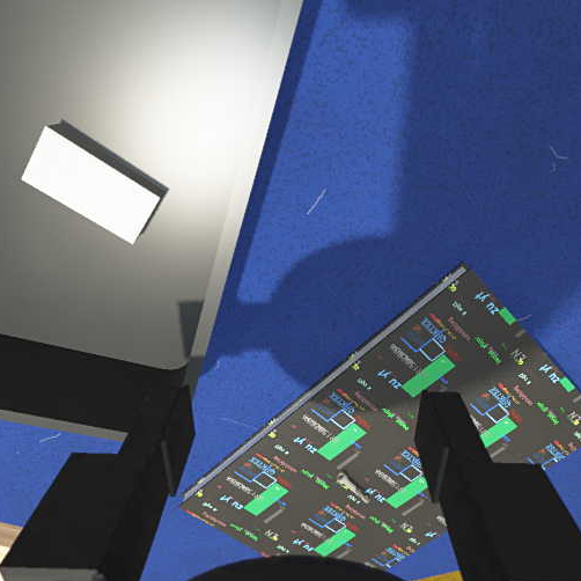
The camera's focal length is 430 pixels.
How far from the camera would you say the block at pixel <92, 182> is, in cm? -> 17
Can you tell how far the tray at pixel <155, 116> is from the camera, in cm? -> 17
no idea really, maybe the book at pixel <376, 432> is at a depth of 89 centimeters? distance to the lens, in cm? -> 24
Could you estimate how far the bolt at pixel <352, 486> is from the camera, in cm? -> 25
